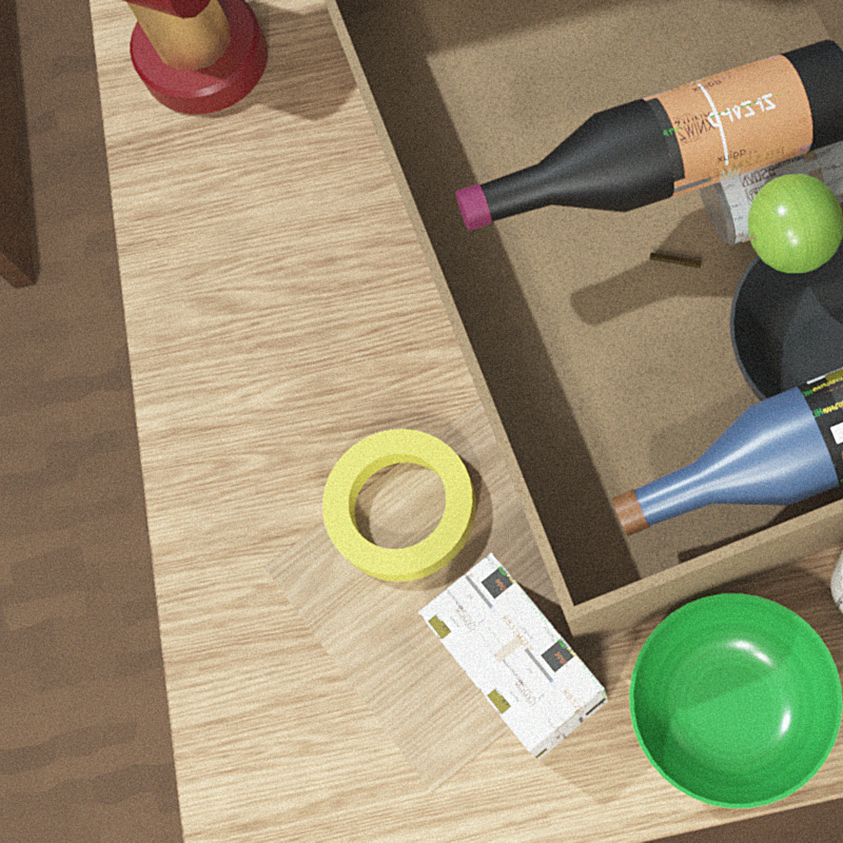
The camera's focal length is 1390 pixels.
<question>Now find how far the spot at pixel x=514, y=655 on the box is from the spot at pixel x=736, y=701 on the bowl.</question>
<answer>6.9 inches.</answer>
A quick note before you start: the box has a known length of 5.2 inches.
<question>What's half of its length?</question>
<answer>2.6 inches.</answer>
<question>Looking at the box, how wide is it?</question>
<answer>2.6 inches.</answer>
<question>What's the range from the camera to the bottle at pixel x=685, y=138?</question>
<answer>39.4 inches.</answer>
